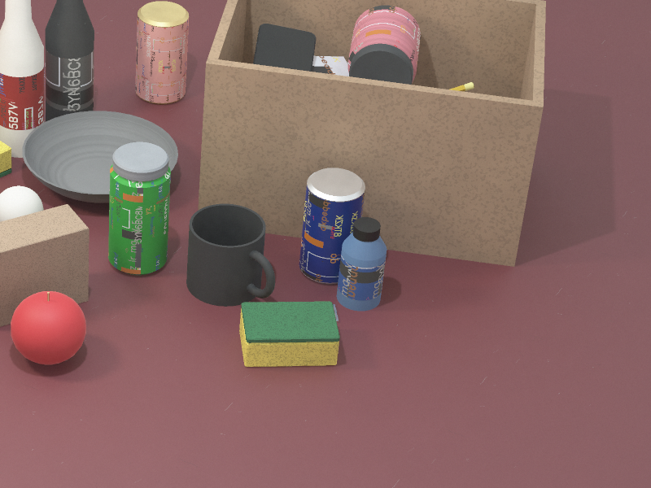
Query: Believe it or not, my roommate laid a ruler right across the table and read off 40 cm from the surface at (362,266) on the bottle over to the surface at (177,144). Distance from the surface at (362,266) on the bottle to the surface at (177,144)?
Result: 40 cm.
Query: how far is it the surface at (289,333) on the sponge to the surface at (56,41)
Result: About 53 cm.
